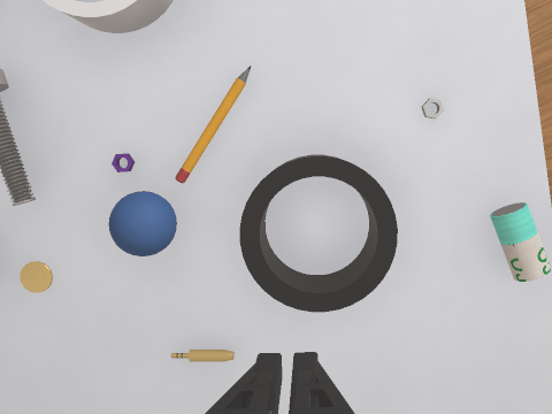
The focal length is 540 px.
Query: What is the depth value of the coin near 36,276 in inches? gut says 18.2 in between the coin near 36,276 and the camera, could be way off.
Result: Looks like 15.9 in.
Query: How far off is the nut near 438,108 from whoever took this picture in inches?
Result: That's 14.6 in.
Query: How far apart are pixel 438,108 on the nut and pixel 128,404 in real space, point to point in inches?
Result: I'd say 12.5 in.
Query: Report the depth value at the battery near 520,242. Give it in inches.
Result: The depth is 14.1 in.
